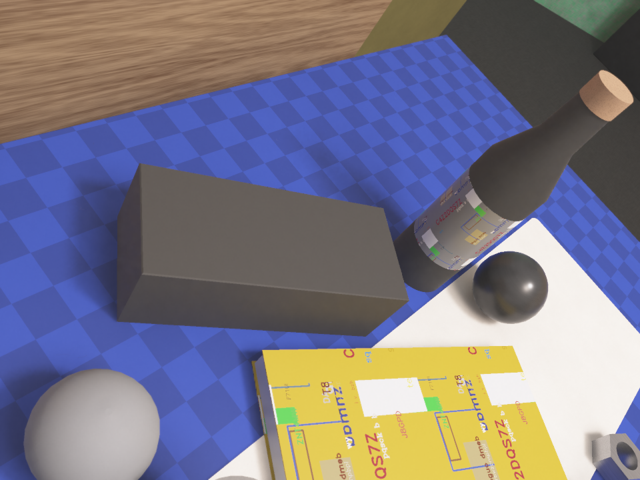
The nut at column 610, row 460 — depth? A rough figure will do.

20 inches.

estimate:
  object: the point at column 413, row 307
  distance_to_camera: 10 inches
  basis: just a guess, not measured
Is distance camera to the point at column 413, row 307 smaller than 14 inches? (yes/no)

No.

